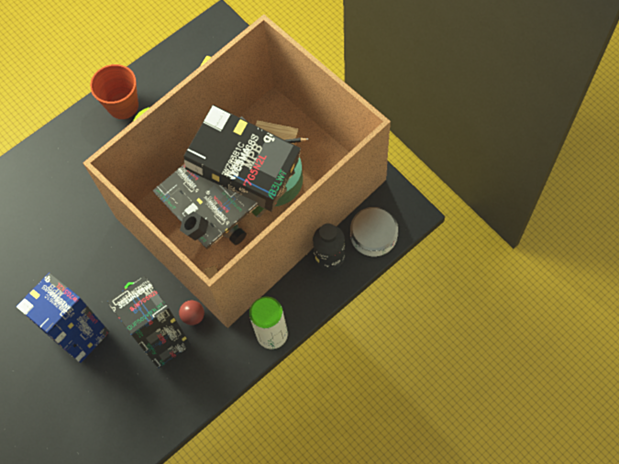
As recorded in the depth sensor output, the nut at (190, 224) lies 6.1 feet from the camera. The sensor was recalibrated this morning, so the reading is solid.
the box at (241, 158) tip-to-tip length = 0.7 feet
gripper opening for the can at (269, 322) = 0.2 feet
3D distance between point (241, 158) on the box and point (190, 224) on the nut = 0.6 feet
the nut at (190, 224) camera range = 6.1 feet
